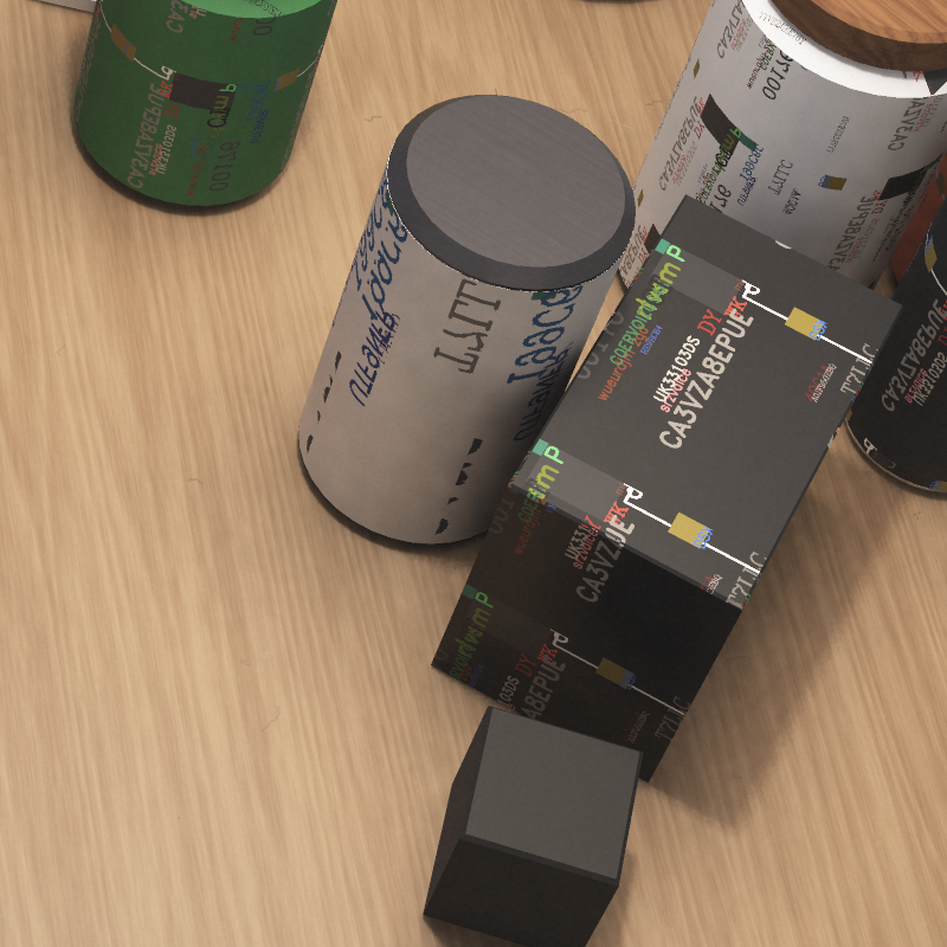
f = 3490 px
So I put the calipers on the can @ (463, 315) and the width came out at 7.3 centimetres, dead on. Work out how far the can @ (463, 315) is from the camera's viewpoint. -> Depth: 101.8 centimetres.
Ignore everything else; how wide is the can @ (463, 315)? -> That's given as 7.3 centimetres.
